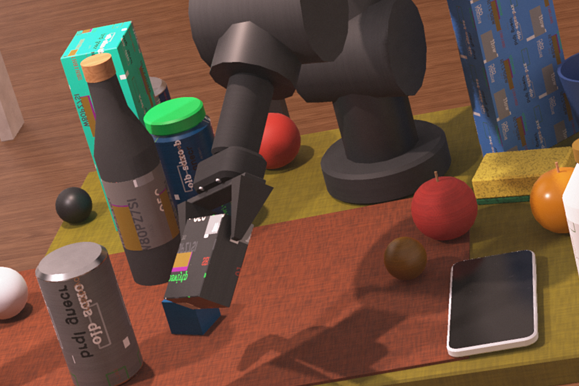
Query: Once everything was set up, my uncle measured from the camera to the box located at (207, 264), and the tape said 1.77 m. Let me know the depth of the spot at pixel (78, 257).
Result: The camera is separated from the spot at pixel (78, 257) by 1.89 m.
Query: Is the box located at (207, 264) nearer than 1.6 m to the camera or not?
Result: no
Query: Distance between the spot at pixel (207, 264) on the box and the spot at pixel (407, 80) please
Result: The distance from the spot at pixel (207, 264) on the box to the spot at pixel (407, 80) is 0.45 m.
